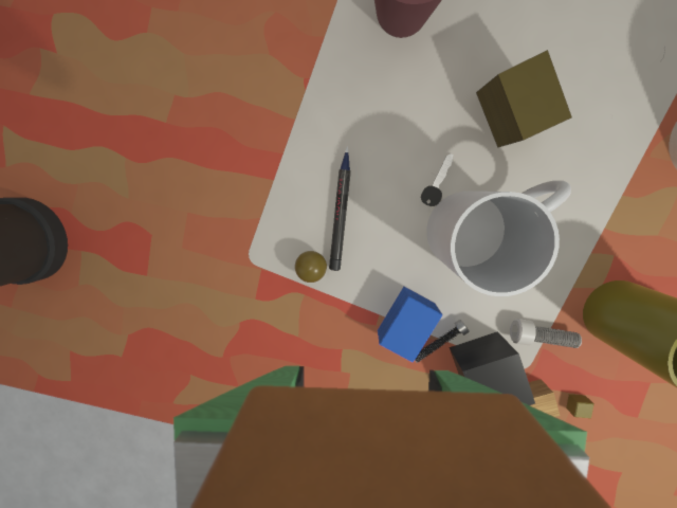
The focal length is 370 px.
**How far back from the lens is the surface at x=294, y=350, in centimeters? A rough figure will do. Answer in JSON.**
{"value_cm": 40}

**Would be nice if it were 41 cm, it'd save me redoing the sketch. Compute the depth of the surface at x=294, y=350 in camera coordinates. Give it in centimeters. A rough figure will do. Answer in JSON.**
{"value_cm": 40}

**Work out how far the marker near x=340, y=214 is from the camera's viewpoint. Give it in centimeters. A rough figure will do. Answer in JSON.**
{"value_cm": 36}

